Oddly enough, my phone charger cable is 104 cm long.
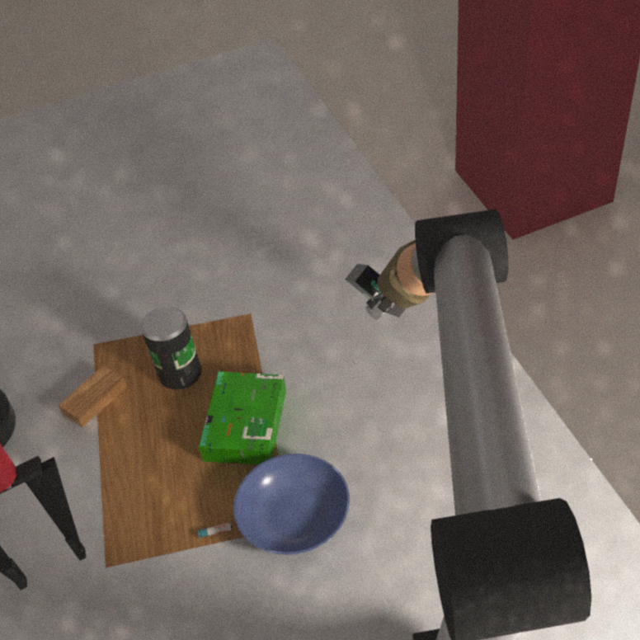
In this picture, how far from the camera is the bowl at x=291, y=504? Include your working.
True span: about 15.5 cm
Opposite edges: (233, 504), (349, 504)
Span in pixels = 349 - 233 = 116 px
Focal length: about 980 px
Distance = focal length * true span / span in pixels = 980 * 15.5 / 116 = 130.9 cm
